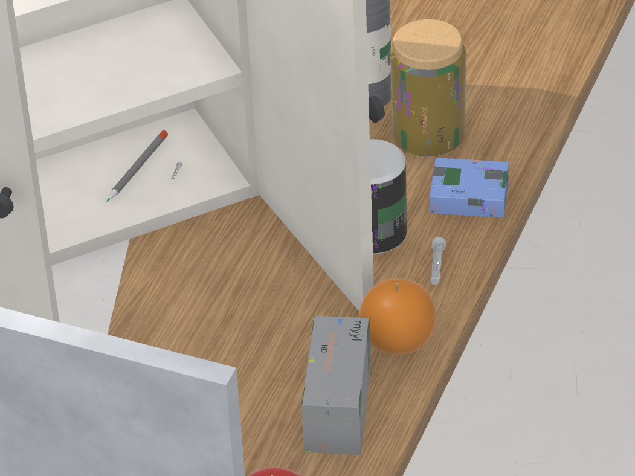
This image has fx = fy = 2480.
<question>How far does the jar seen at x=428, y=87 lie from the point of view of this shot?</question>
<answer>roughly 2.78 m</answer>
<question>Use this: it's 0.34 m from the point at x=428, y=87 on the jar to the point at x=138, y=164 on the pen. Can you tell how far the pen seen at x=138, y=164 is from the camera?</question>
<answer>roughly 2.81 m</answer>
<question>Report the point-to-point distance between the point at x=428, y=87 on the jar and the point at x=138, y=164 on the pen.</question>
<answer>0.34 m</answer>
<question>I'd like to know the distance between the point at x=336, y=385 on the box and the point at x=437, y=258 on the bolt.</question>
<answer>roughly 0.27 m</answer>
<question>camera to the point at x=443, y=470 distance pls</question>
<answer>roughly 3.36 m</answer>
